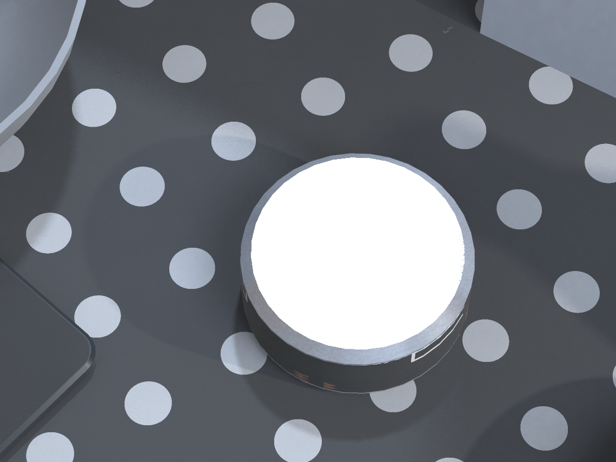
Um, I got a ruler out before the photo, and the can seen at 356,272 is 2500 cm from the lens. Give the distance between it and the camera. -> That 2500 cm doesn't fit this picture. I'd estimate 78.8 cm.
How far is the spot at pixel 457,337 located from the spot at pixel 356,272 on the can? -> Roughly 5 cm
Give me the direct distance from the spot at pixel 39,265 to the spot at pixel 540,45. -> Roughly 21.3 cm
